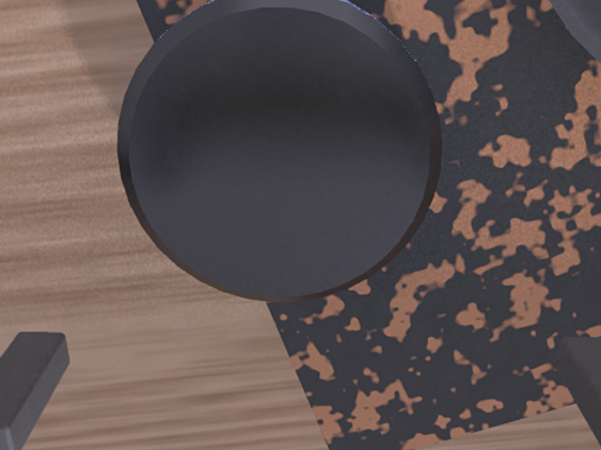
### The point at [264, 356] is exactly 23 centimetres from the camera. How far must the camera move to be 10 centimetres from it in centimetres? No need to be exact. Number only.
13

